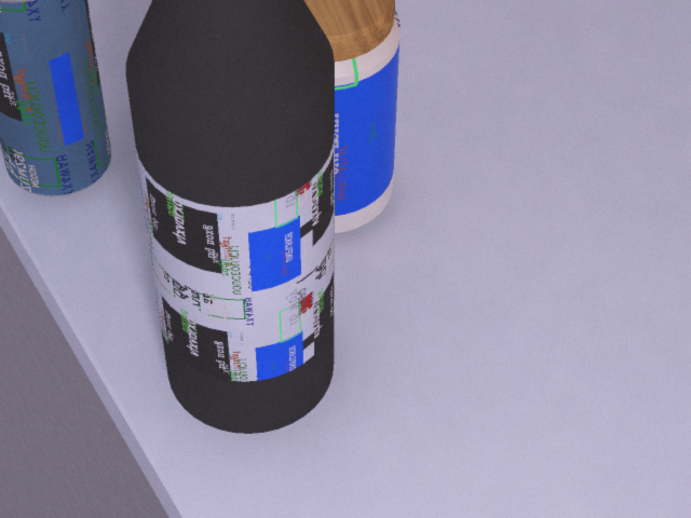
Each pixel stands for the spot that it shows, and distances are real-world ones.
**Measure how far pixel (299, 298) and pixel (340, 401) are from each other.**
Around 8.8cm.

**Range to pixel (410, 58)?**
Around 83.6cm.

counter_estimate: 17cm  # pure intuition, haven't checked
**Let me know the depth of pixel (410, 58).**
Around 83.6cm.

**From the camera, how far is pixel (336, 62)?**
Around 66.8cm.

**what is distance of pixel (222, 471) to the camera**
Around 66.8cm.

